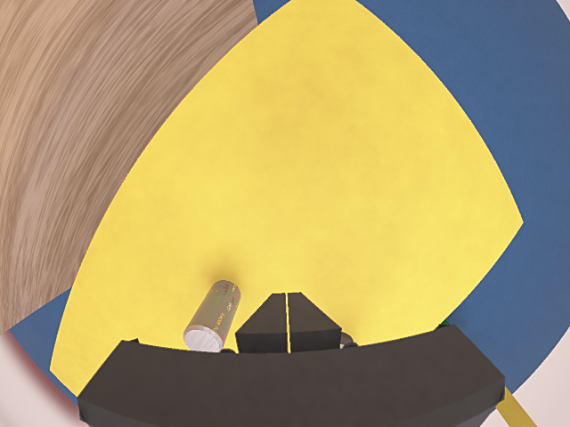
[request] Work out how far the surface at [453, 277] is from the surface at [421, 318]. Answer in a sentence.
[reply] In the real scene, the surface at [453, 277] and the surface at [421, 318] are separated by 10.1 centimeters, point to point.
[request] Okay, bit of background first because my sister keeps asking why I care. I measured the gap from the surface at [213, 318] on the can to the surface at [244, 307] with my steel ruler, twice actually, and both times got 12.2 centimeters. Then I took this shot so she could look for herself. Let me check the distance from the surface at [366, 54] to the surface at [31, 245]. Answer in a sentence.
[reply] Measured point to point, the surface at [366, 54] and the surface at [31, 245] are 98.6 centimeters apart.
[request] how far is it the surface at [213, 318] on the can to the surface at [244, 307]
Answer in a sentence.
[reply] The direct distance between the surface at [213, 318] on the can and the surface at [244, 307] works out to 12.2 centimeters.
